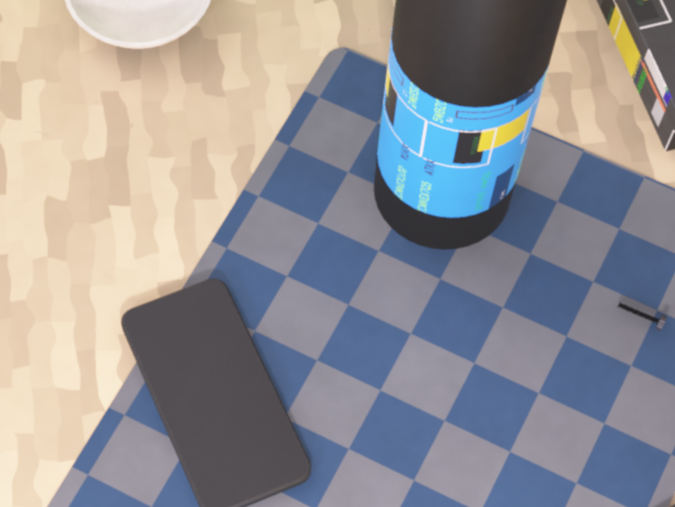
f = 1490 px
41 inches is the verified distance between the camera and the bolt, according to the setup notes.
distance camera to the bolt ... 41 inches
